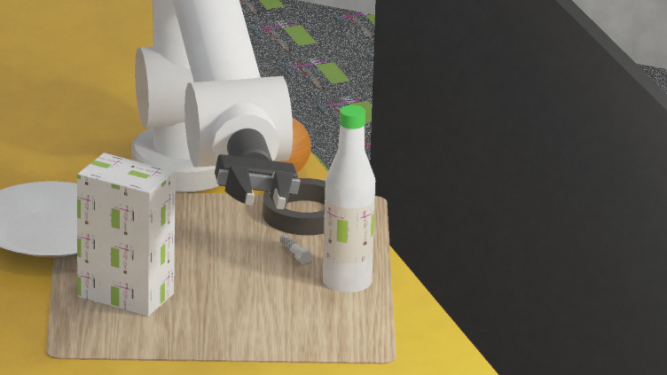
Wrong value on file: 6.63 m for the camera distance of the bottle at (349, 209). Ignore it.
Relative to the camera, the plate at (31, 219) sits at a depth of 5.53 m.
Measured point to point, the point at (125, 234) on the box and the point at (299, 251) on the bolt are 0.26 m apart.
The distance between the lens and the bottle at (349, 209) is 5.34 m.
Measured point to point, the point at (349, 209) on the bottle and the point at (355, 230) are 0.03 m apart.
